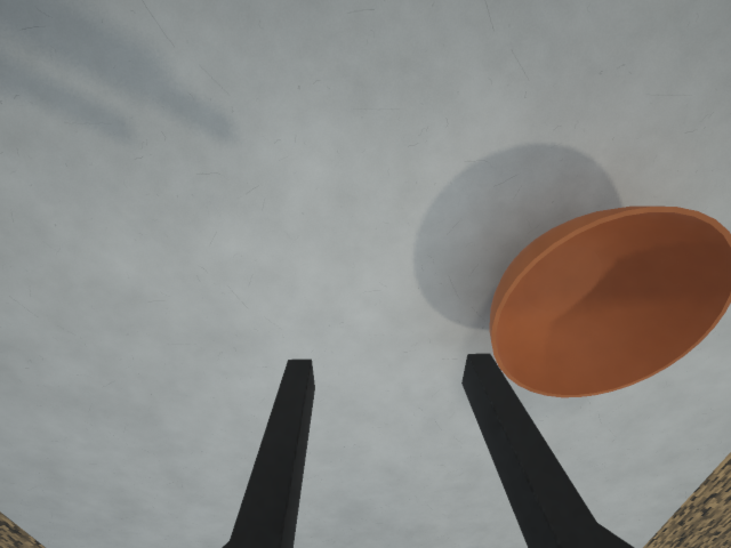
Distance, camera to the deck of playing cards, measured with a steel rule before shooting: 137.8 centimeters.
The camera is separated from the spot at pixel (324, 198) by 20.7 centimeters.
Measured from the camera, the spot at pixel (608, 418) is 32.7 centimeters away.
